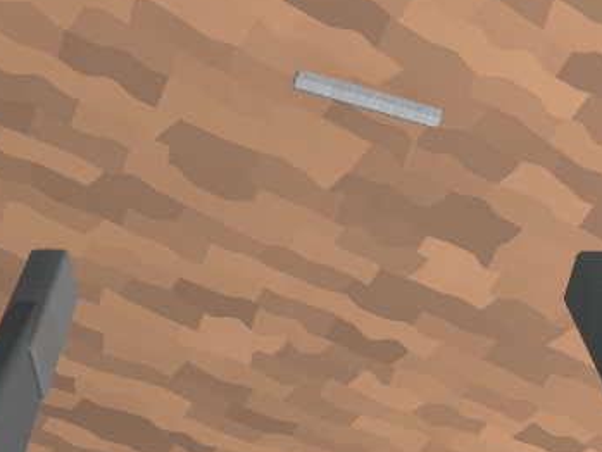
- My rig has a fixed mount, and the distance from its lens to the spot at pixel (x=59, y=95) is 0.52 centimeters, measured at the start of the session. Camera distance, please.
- That 0.52 centimeters doesn't fit this picture. I'd estimate 24.8 centimeters.
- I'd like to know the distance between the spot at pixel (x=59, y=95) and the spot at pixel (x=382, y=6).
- about 11.1 centimeters
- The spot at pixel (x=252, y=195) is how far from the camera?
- about 27.1 centimeters
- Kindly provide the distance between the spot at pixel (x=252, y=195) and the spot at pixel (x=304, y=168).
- about 2.2 centimeters
